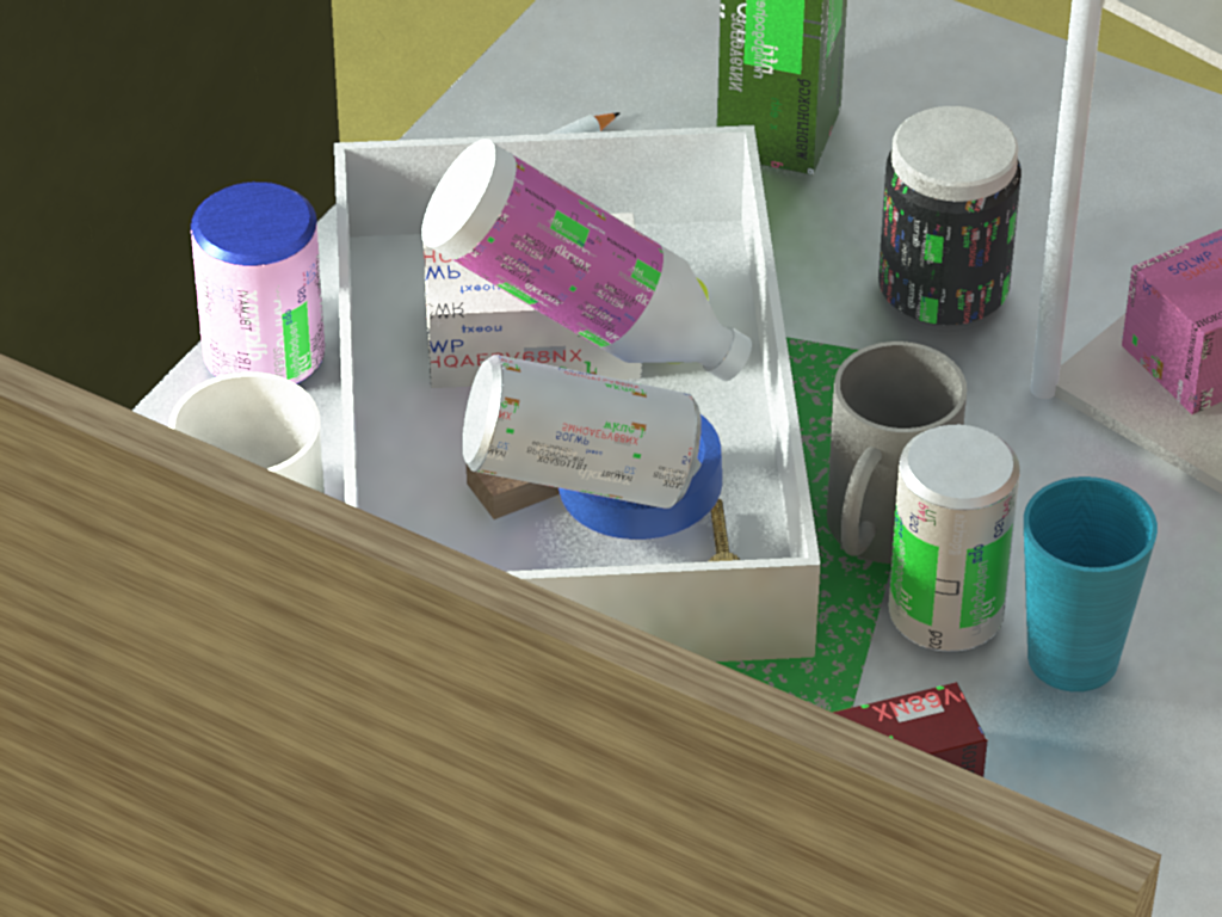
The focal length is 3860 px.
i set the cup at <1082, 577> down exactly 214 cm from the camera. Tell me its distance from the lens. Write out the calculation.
Distance from the camera = 214.0 cm, as given
Answer: 214.0 cm
